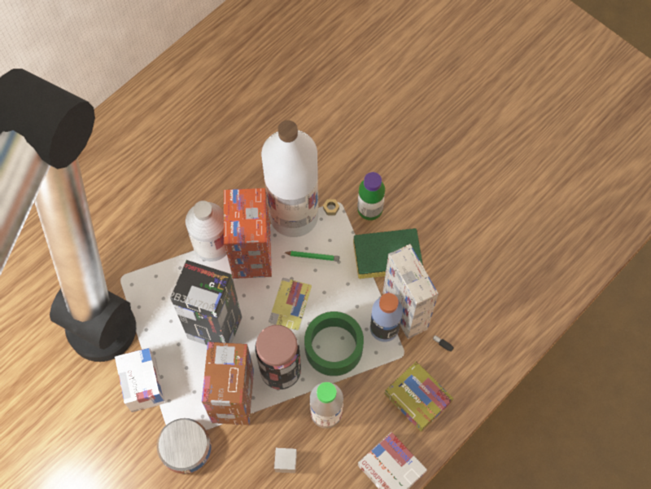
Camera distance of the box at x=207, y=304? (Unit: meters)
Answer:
1.49
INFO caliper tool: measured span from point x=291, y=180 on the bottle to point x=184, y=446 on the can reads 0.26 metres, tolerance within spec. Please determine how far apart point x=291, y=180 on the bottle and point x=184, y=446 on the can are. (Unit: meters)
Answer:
0.26
